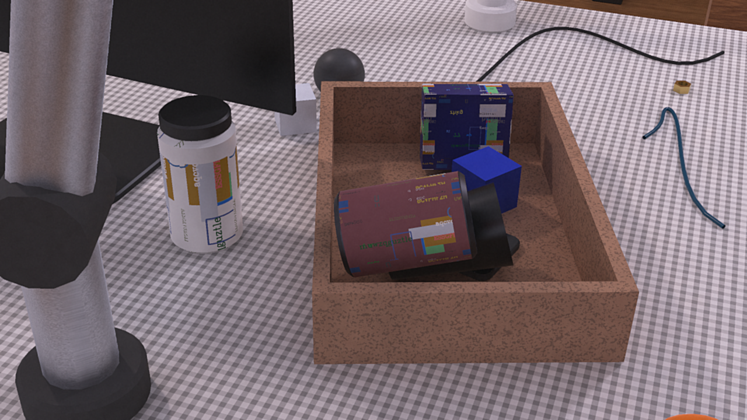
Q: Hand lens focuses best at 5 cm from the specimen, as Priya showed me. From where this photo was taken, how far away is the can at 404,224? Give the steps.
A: Real size ≈ 10.9 cm
Endpoints: (337, 236), (471, 213)
Apparent size = √((471 - 337)² + (236 - 213)²) = 136 px
Focal length ≈ 940 px
Distance from the camera = focal length · real size / apparent size = 940 · 10.9 / 136 = 75.3 cm
